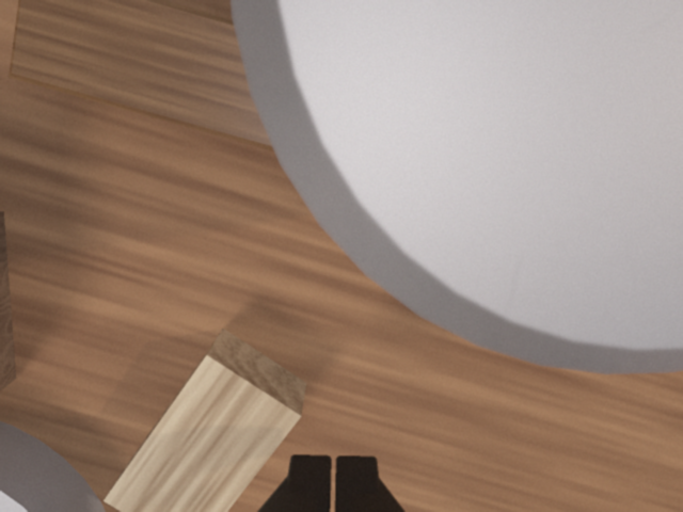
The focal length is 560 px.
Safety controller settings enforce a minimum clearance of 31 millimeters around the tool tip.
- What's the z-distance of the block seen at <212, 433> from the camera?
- ~160 millimeters.
